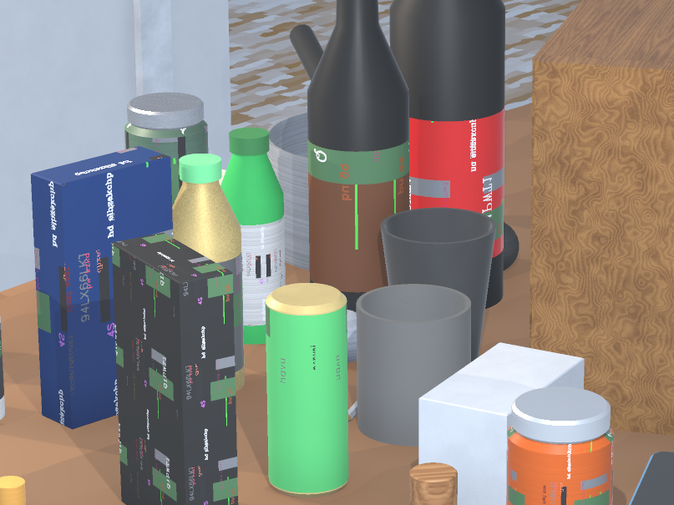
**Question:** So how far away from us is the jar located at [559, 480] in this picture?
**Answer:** Estimated at 173 centimetres.

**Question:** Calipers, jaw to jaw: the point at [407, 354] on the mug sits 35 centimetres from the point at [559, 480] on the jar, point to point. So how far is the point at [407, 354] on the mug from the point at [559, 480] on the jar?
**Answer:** 35 centimetres

